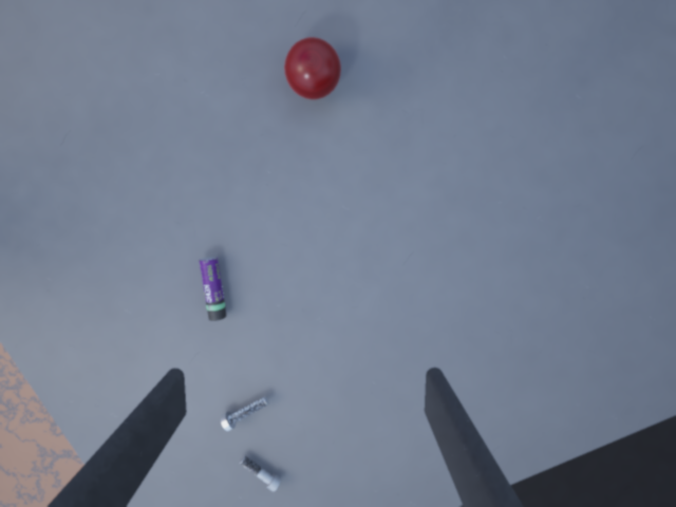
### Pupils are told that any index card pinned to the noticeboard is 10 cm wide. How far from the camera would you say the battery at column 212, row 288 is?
31 cm

